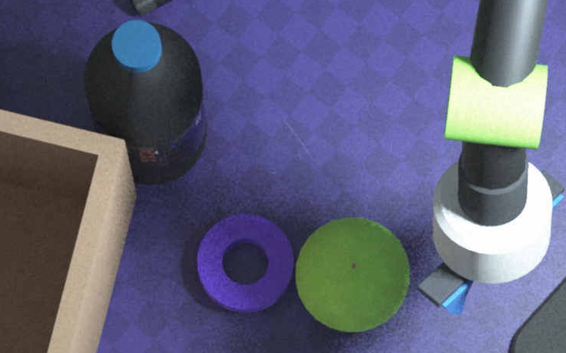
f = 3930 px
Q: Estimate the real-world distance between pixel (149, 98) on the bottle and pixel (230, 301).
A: around 0.24 m
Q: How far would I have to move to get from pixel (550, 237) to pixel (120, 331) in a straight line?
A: around 0.3 m
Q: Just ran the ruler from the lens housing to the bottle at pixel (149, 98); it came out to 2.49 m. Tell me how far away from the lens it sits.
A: 2.49 m
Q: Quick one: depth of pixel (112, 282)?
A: around 2.68 m
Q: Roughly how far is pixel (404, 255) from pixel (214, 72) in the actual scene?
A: around 0.19 m
